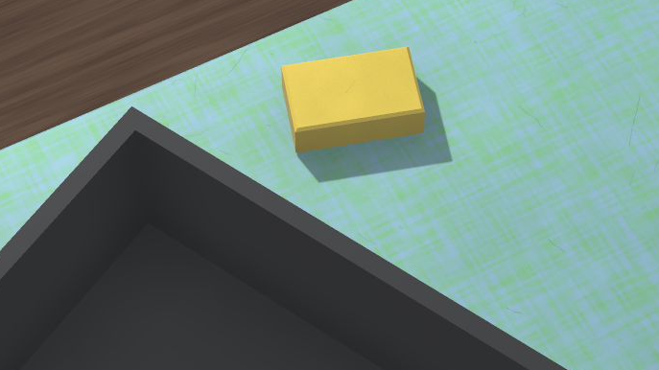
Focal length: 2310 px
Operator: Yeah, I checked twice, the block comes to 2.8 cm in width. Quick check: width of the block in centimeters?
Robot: 2.8 cm
